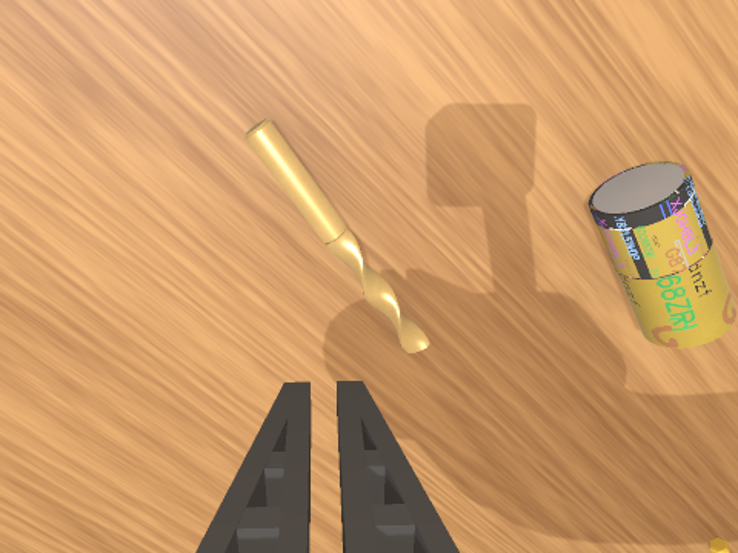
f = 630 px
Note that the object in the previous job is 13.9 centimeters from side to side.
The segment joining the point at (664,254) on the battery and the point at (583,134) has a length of 5.1 centimeters.
